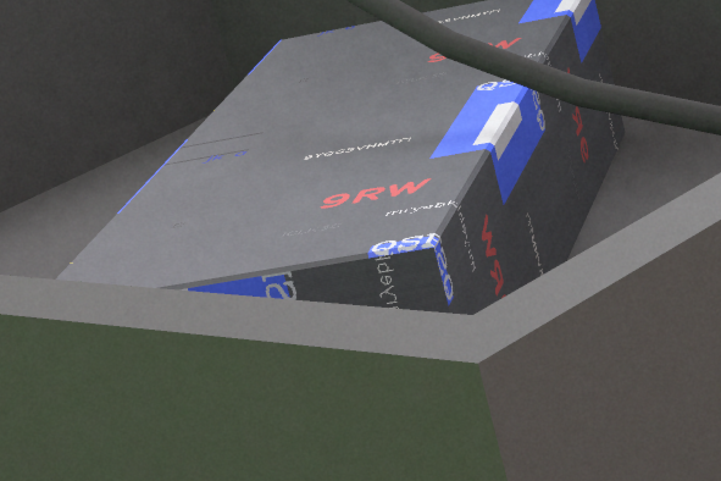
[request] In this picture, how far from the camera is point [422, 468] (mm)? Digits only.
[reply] 331
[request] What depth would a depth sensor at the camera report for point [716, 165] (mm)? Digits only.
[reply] 622
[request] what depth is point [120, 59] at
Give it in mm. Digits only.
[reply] 769
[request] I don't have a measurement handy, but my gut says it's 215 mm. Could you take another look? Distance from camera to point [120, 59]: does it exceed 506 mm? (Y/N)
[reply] Y.
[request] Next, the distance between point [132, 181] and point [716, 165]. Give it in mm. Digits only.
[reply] 184
